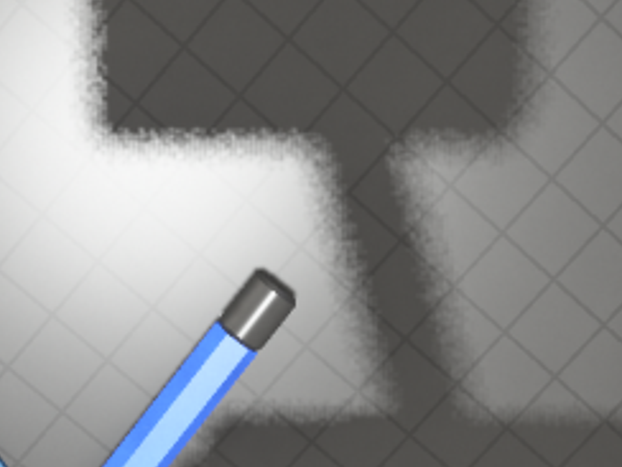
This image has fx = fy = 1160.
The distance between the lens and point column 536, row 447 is 23cm.
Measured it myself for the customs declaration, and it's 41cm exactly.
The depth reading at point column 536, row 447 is 41cm.
